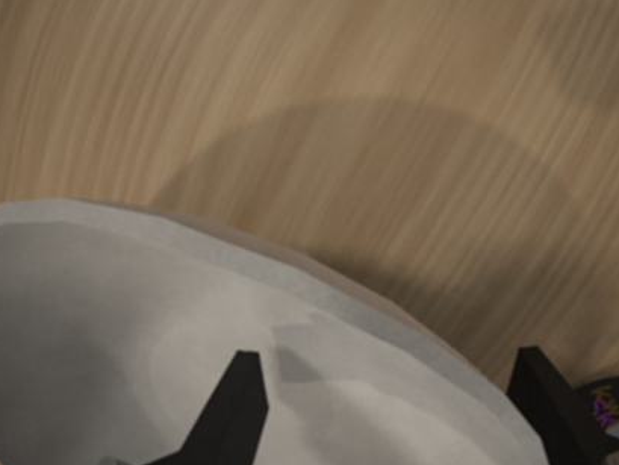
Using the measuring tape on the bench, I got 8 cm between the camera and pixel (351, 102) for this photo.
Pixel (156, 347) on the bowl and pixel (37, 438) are 6.4 cm apart.
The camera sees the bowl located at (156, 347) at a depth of 10.6 cm.
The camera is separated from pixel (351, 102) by 8 cm.
